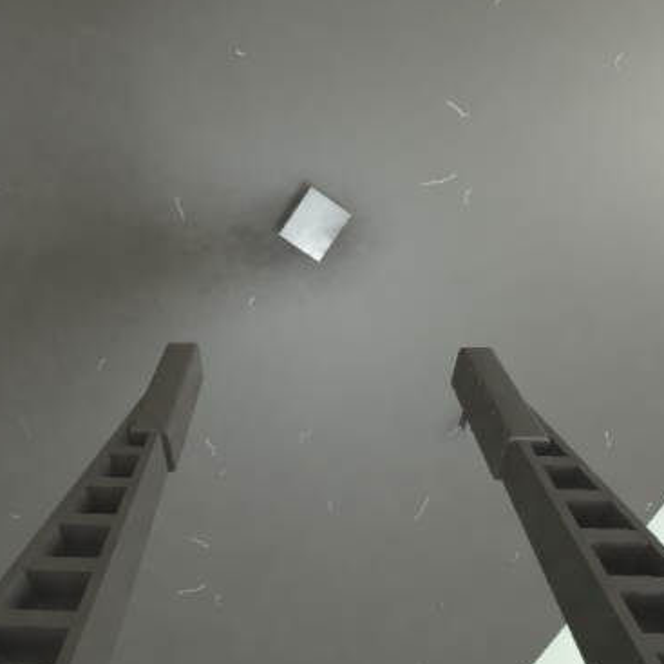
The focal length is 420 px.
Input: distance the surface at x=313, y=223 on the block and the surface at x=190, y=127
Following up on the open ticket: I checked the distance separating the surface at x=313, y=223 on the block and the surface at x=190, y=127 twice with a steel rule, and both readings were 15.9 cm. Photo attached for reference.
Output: 15.9 cm
